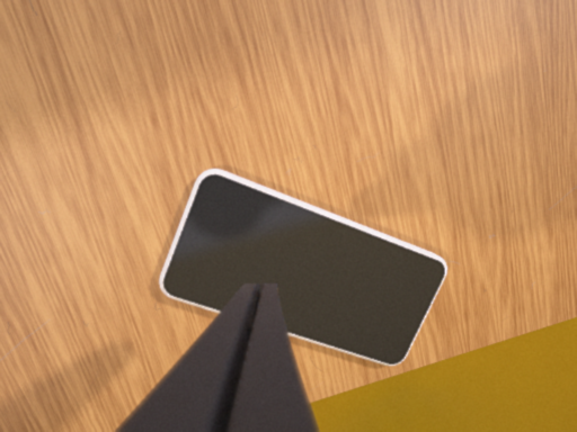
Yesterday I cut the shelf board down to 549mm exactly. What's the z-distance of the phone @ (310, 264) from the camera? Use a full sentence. The camera sees the phone @ (310, 264) at a depth of 196mm.
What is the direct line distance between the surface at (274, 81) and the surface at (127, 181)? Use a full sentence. As the crow flies, the surface at (274, 81) to the surface at (127, 181) is 84mm.
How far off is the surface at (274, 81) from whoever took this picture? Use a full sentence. The distance between the lens and the surface at (274, 81) is 184mm.
